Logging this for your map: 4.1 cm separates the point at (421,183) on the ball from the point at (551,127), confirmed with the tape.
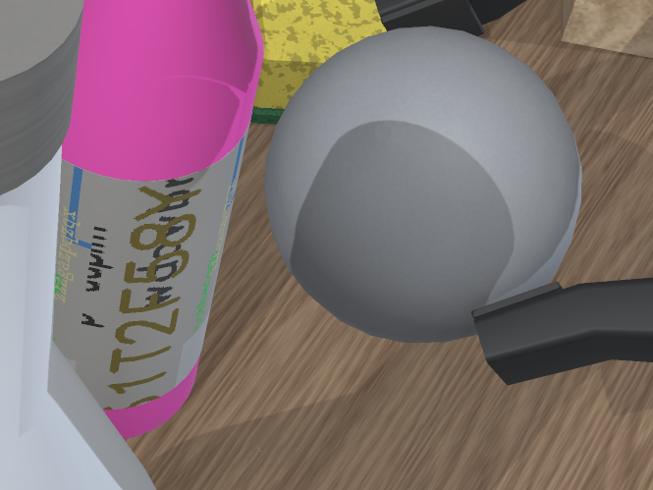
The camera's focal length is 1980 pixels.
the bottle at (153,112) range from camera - 53.1 cm
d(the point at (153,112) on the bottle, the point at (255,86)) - 3.8 cm
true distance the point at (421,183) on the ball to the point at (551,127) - 4.1 cm
